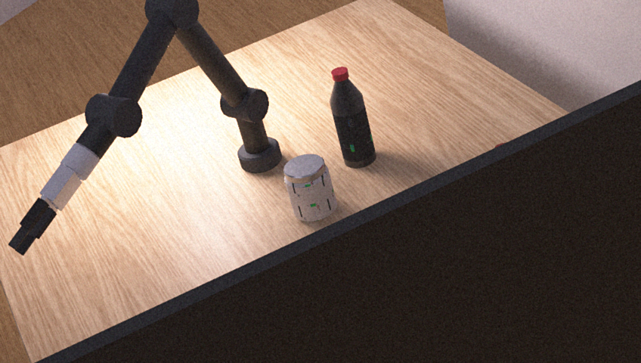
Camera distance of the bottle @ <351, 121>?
Roughly 197.5 cm from the viewpoint.
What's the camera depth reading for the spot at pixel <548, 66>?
I'd say 239.3 cm.
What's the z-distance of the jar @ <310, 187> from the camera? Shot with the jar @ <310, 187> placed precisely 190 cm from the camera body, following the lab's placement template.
It's 190 cm.
